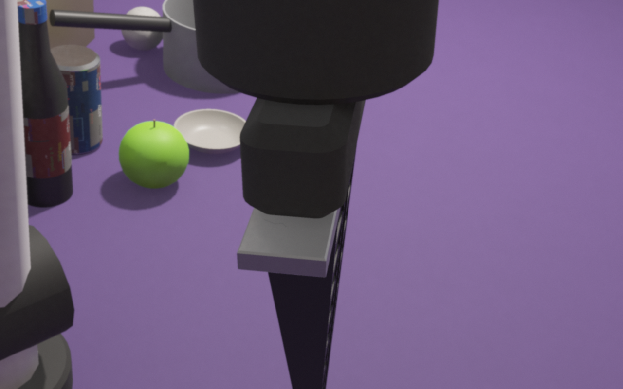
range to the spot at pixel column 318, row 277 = 23.1 cm.
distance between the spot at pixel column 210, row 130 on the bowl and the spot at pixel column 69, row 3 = 29.5 cm.
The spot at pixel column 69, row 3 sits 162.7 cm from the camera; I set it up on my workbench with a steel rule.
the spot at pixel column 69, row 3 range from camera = 162.7 cm.
